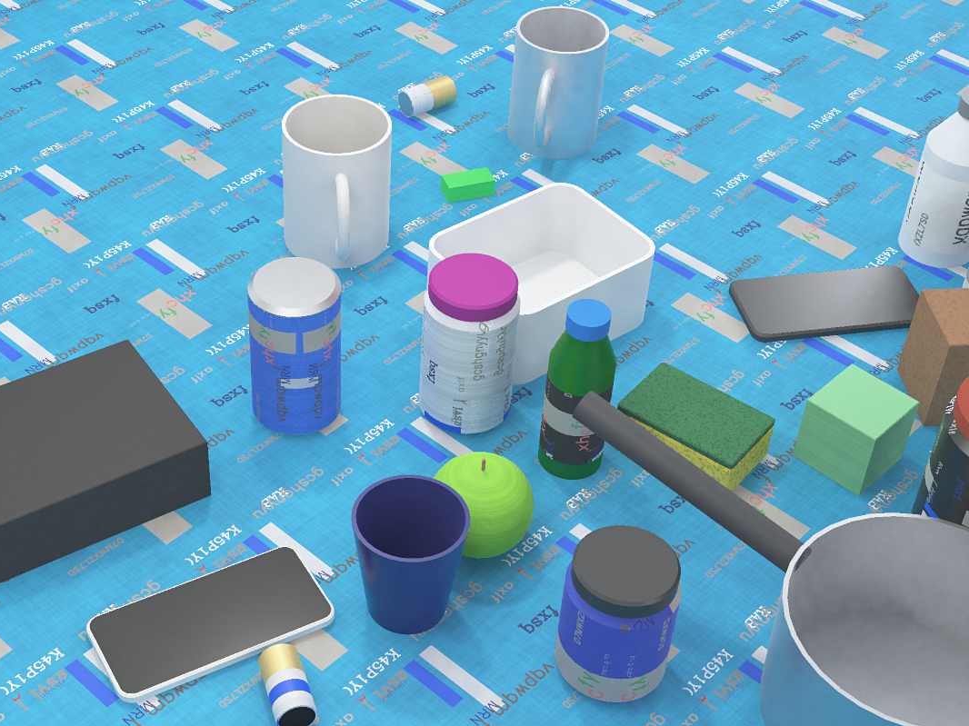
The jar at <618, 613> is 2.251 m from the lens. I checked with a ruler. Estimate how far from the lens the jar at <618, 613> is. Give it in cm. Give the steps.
Distance from the camera ≈ 225.1 cm (as stated)
No estimate is needed, so the answer is 225.1 cm.
